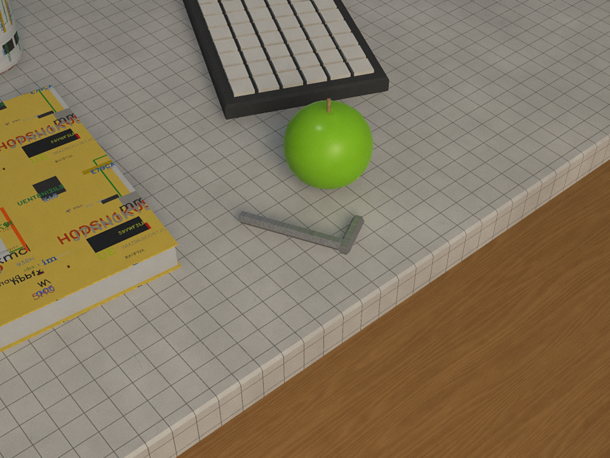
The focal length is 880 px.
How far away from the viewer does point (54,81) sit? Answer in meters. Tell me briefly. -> Roughly 0.701 m from the viewpoint.
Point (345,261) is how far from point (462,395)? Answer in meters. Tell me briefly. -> About 0.953 m apart.
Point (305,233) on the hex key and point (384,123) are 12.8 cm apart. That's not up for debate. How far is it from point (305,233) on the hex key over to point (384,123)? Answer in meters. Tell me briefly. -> 0.128 m
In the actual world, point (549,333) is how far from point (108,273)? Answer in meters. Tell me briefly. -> I get 1.088 m.
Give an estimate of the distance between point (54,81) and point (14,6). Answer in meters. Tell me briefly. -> 0.118 m
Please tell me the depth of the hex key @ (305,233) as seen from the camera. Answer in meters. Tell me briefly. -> That's 0.534 m.
